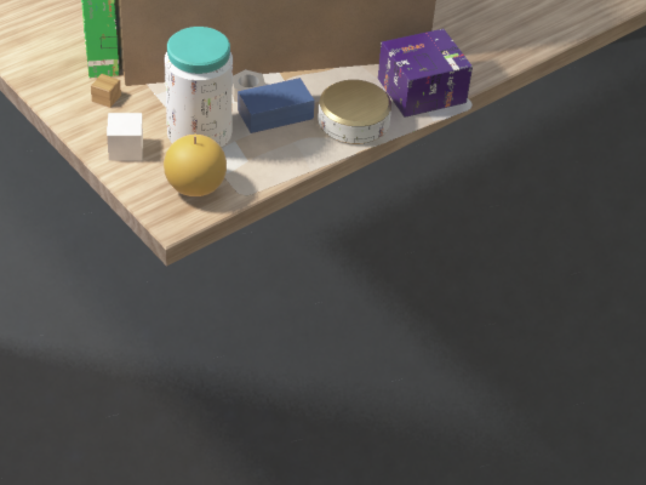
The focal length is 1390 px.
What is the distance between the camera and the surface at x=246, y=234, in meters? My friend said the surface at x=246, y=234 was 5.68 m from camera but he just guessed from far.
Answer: Around 2.7 m
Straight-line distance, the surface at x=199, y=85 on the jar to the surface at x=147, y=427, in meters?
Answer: Around 0.98 m
